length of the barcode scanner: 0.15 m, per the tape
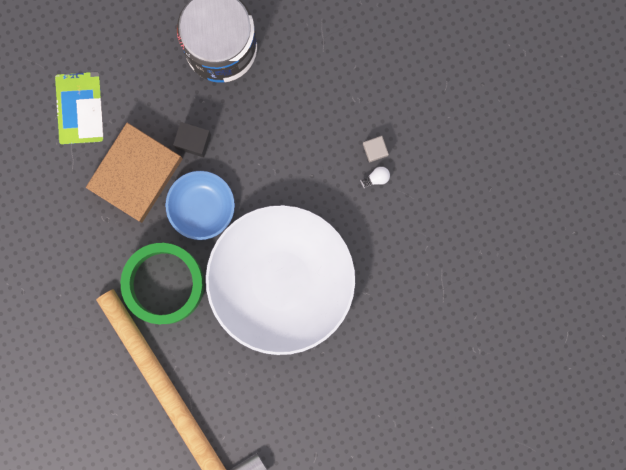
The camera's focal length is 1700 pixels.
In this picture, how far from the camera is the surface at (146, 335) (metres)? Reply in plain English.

The camera is 2.08 m from the surface at (146, 335).

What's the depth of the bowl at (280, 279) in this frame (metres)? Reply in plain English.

The bowl at (280, 279) sits about 2.08 m away.

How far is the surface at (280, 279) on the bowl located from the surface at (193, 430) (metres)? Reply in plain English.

0.21 m or so.

